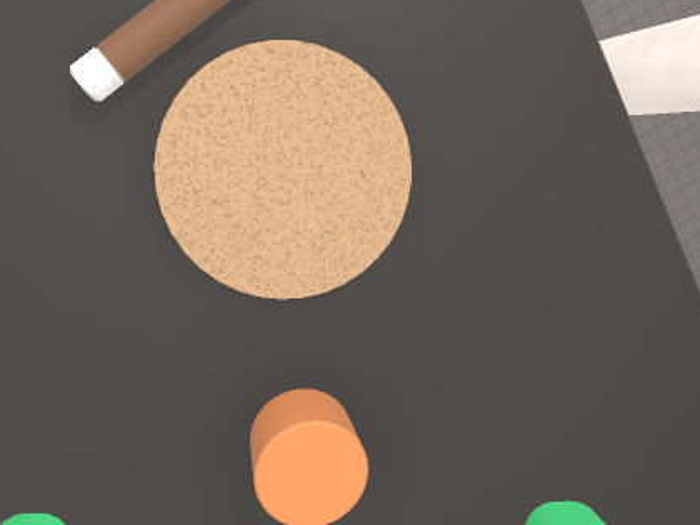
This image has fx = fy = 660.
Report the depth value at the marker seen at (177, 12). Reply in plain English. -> Seen from the camera, the marker seen at (177, 12) lies at a depth of 200 millimeters.
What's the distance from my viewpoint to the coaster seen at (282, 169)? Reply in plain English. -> The distance from the camera to the coaster seen at (282, 169) is 224 millimeters.
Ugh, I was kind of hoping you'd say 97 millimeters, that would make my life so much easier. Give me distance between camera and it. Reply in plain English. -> Along the camera's viewing axis, the coaster seen at (282, 169) is 224 millimeters out.
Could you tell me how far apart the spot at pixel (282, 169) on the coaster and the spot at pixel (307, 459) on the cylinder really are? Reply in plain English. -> In the real scene, the spot at pixel (282, 169) on the coaster and the spot at pixel (307, 459) on the cylinder are separated by 97 millimeters, point to point.
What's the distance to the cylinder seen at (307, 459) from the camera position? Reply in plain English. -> The cylinder seen at (307, 459) is at a depth of 216 millimeters.
